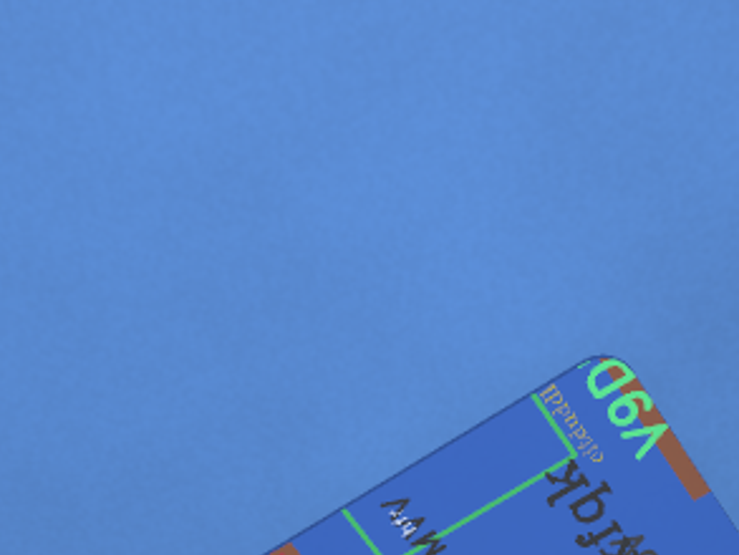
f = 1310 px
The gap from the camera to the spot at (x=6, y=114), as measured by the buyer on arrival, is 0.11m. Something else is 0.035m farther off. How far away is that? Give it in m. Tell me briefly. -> That comes to 0.145m.
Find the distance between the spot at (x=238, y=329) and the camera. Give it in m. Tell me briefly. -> Depth: 0.116m.
